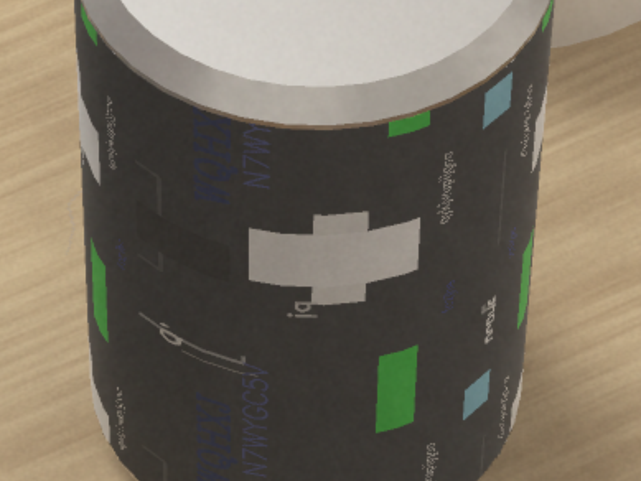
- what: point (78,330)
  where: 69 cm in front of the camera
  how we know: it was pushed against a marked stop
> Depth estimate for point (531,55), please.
Seen from the camera, point (531,55) lies at a depth of 59.4 cm.
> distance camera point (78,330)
The z-distance from the camera to point (78,330) is 69 cm.
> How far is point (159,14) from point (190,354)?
The distance from point (159,14) to point (190,354) is 6.5 cm.
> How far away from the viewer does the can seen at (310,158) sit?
The distance between the lens and the can seen at (310,158) is 58.2 cm.
